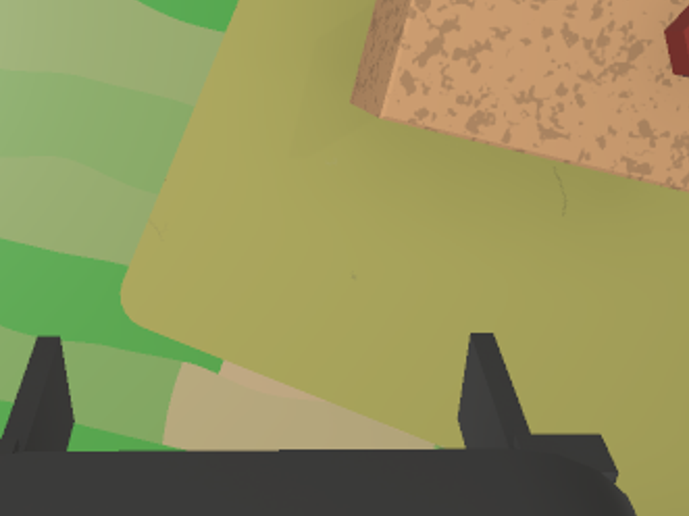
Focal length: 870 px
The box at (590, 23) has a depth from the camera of 186 mm.
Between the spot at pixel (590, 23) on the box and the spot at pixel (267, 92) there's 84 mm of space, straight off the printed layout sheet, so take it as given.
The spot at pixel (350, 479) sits 124 mm from the camera.
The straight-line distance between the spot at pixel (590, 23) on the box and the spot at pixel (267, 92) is 84 mm.
